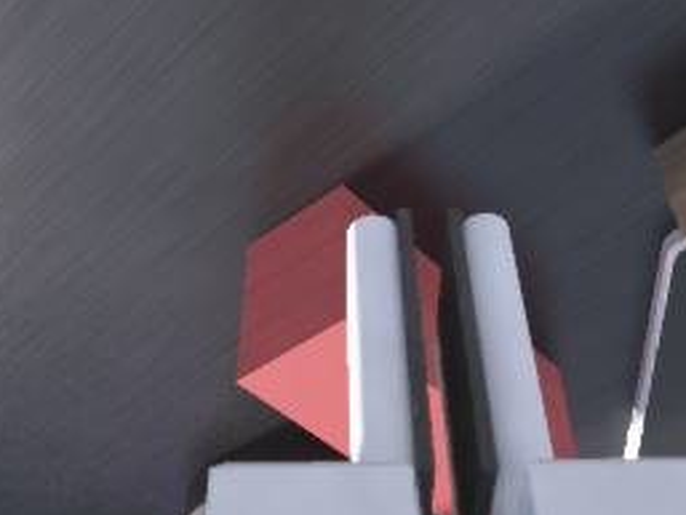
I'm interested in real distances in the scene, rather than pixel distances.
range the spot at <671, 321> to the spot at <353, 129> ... 12.6 cm.
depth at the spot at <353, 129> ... 29 cm.
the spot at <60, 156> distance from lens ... 29.6 cm.
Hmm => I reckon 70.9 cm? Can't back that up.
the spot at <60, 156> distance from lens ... 29.6 cm.
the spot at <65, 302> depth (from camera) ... 34.1 cm.
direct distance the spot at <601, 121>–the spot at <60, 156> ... 15.4 cm.
